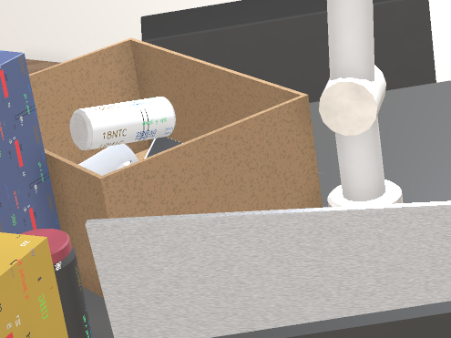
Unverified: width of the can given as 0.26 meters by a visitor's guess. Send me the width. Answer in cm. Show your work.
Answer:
Distance ≈ 201.7 cm
Edges: (119, 103), (126, 142)
Size in pixels = √((126 - 119)² + (142 - 103)²) = 40 px
Focal length ≈ 1570 px
Physical size = distance · size in pixels / focal length = 201.7 · 40 / 1570 = 5.1 cm
